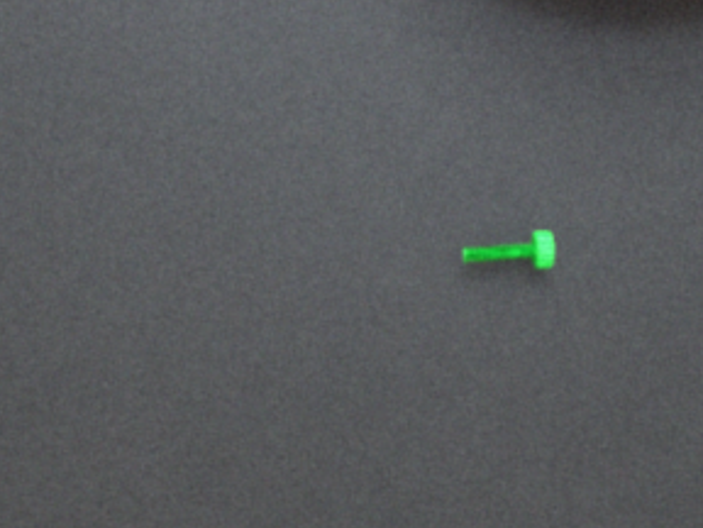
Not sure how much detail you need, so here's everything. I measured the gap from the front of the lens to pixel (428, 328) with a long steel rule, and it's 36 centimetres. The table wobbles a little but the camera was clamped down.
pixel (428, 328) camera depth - 36 centimetres
